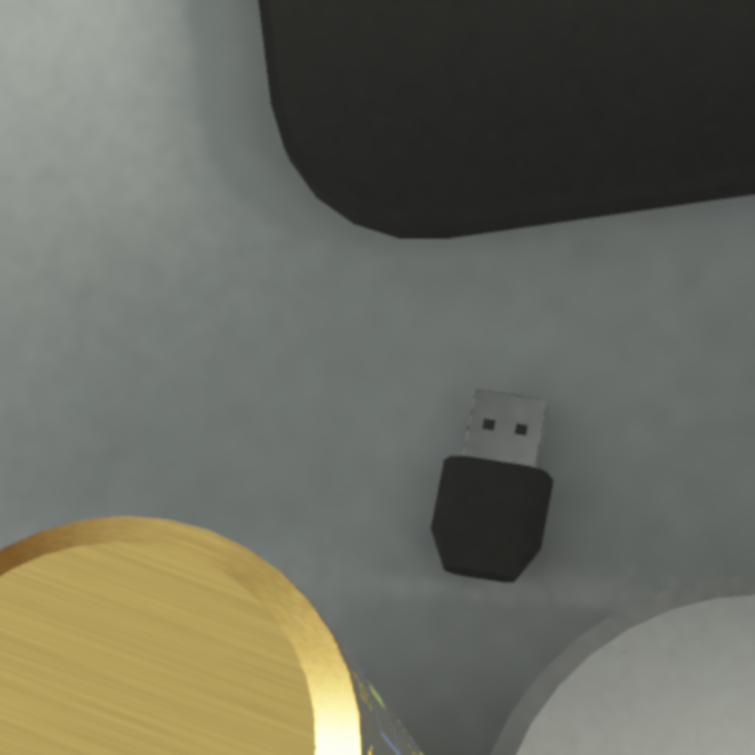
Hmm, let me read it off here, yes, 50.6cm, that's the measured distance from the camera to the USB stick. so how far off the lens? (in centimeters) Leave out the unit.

50.6

